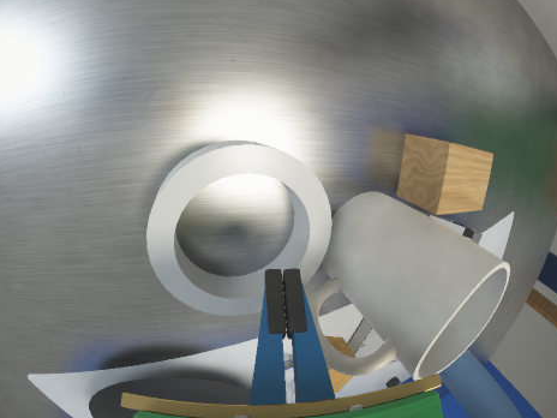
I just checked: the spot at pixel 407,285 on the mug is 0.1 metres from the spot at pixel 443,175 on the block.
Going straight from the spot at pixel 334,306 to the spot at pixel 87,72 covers 0.298 metres.
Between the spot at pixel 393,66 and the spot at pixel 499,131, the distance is 0.237 metres.
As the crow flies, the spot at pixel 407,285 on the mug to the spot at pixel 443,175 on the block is 0.1 metres.
